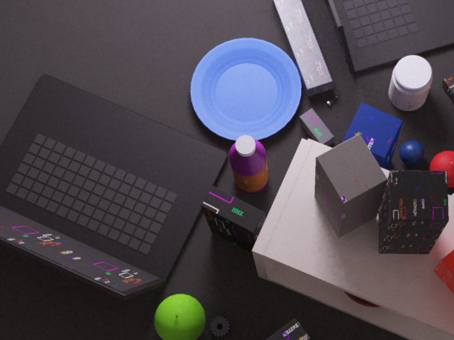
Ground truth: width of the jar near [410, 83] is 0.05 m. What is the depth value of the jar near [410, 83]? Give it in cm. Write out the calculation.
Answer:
Physical size = 5.0 cm (your figure)
Endpoints: (391, 76), (429, 89)
Size in the image = √((429 − 391)² + (89 − 76)²) = 40 px
Focal length ≈ 960 px
Distance from the camera = focal length × physical size ÷ size in the image = 960 × 5.0 ÷ 40 = 120.0 cm
